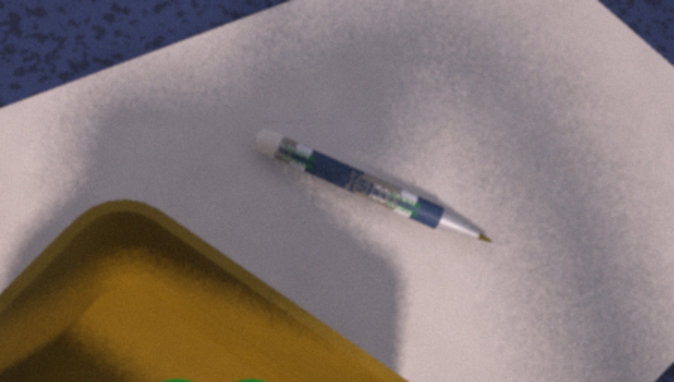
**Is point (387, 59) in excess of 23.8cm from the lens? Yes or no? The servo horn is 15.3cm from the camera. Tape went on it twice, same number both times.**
Yes.

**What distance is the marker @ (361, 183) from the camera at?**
About 31.7cm.

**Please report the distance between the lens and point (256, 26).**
About 36.6cm.

